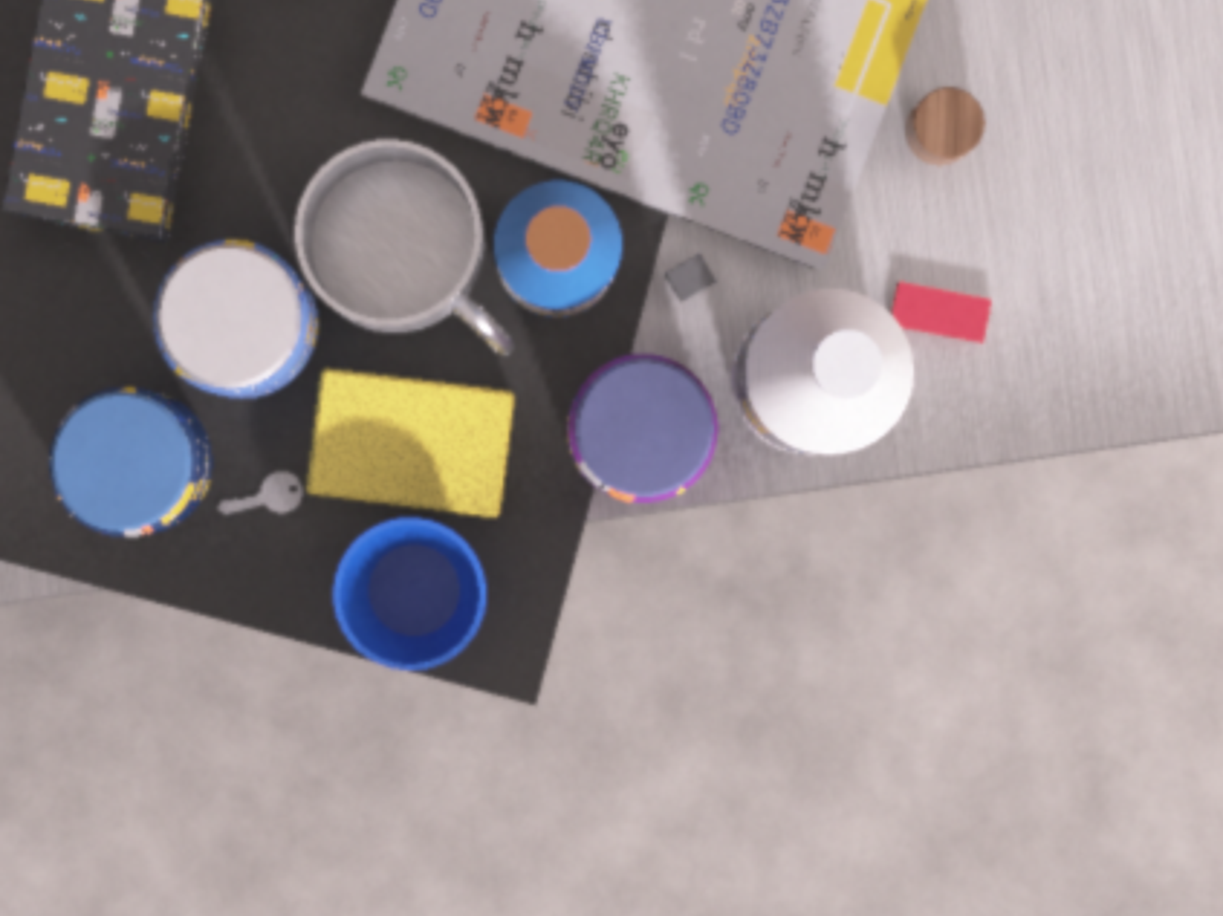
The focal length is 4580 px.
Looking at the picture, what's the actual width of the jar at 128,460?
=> 0.08 m
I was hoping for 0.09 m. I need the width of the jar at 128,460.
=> 0.08 m
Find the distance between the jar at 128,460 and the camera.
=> 2.18 m
